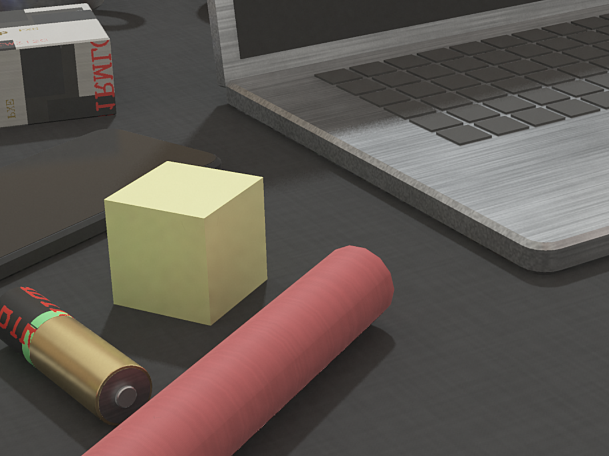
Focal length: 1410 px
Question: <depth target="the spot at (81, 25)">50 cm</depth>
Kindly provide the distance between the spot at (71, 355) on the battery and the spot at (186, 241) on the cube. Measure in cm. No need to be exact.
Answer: It comes to 5 cm.

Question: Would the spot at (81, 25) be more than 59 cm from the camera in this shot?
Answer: No

